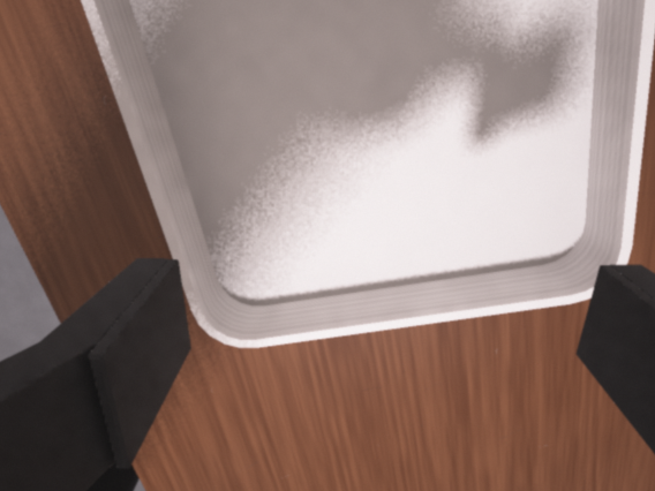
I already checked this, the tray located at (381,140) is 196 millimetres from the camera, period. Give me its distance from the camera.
196 millimetres
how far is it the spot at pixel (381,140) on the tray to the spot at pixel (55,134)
143 millimetres
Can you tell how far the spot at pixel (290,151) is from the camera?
199 millimetres
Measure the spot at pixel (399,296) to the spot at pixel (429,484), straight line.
149 millimetres
